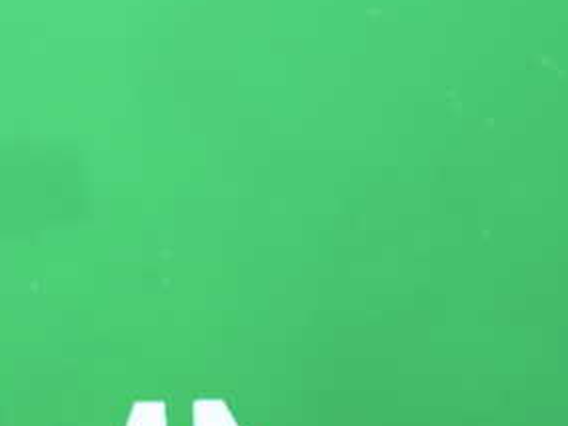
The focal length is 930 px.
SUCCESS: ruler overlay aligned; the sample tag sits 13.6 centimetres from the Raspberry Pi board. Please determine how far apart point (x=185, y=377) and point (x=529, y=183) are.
10.9 centimetres.
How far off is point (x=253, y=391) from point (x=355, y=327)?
3.4 centimetres.
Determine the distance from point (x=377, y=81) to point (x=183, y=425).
10.9 centimetres.
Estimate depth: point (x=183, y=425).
26.3 centimetres.
